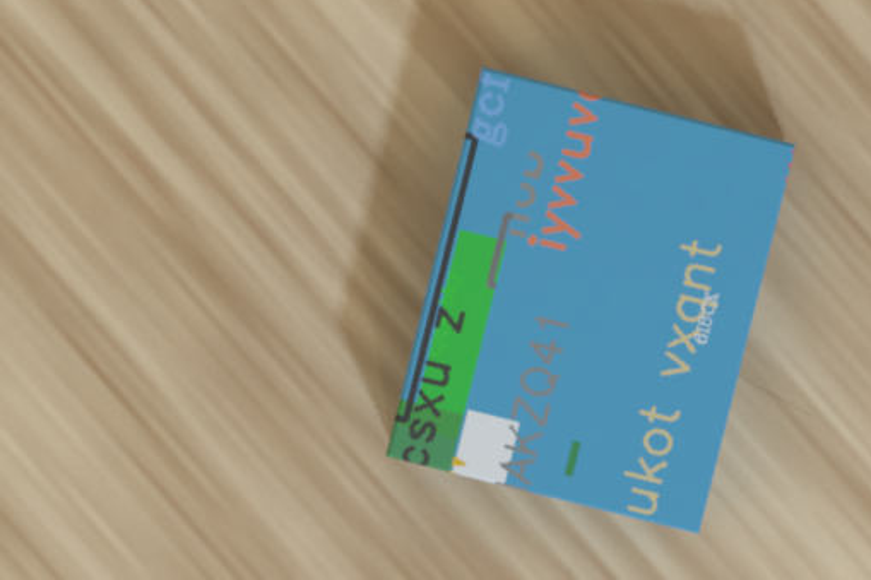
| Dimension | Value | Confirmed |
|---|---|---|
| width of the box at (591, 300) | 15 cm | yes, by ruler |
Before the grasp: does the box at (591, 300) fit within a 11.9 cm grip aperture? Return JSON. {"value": false}
